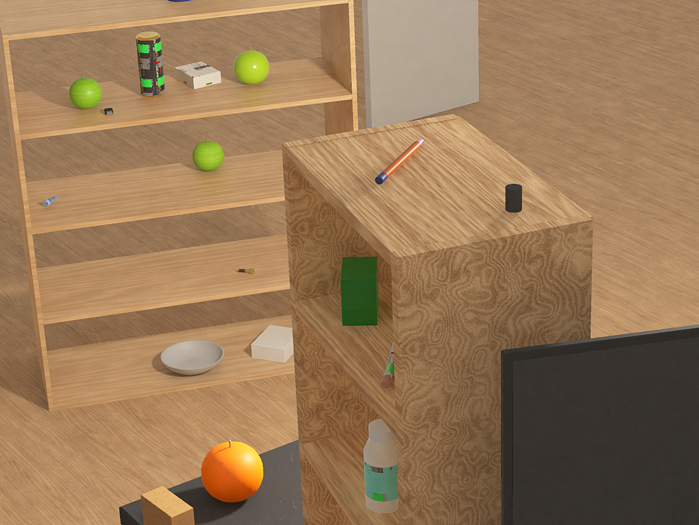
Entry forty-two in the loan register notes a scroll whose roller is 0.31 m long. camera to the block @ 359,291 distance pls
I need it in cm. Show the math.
Physical span ≈ 7.7 cm
Endpoints: (358, 256), (360, 325)
Span in the image = √((360 - 358)² + (325 - 256)²) = 69 px
Focal length ≈ 1750 px
Depth = focal length · physical span / span in the image = 1750 · 7.7 / 69 = 195.3 cm
